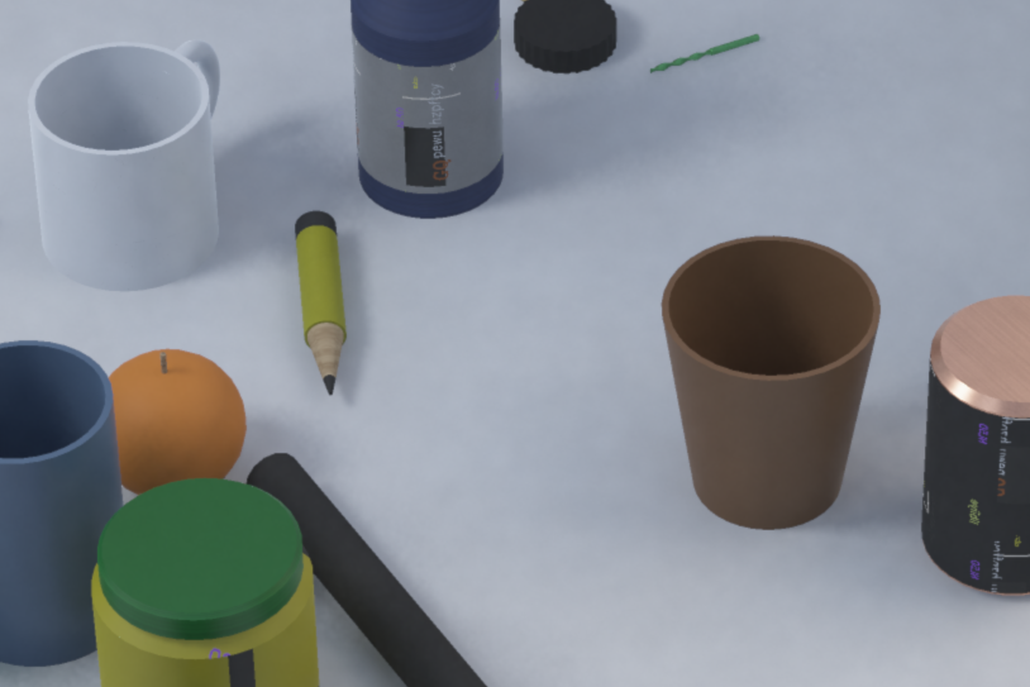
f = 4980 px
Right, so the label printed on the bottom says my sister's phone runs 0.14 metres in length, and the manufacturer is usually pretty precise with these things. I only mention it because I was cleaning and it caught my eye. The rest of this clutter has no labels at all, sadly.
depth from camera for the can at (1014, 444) Approx. 2.03 metres
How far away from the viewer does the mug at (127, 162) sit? Approx. 2.18 metres
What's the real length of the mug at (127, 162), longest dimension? Approx. 0.11 metres
